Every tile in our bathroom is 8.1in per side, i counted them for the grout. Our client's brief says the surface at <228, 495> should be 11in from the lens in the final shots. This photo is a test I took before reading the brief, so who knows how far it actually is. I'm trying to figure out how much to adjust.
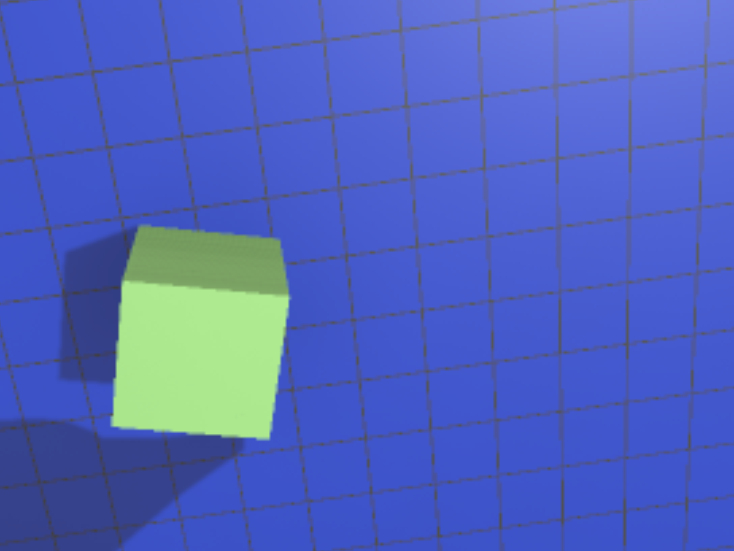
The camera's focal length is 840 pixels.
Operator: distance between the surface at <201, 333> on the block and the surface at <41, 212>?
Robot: The surface at <201, 333> on the block and the surface at <41, 212> are 2in apart.
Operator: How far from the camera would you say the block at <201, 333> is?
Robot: The camera sees the block at <201, 333> at a depth of 7in.
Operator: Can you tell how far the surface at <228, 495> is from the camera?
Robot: Measured from the camera, the surface at <228, 495> is 10in away.
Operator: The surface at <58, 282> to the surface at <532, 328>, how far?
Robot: Between the surface at <58, 282> and the surface at <532, 328>, the distance is 5in.
